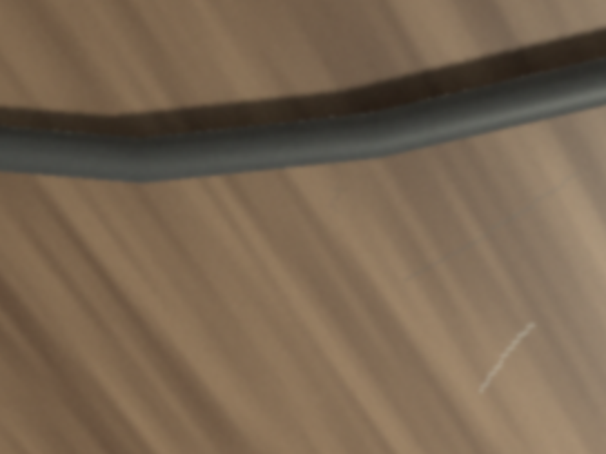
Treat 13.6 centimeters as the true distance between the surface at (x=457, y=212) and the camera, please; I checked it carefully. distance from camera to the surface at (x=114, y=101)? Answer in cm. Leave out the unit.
12.9

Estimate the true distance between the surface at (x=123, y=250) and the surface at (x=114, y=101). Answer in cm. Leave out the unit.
1.7

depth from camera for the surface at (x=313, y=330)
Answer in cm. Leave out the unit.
14.1

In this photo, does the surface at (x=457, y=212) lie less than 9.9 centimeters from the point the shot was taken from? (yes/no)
No

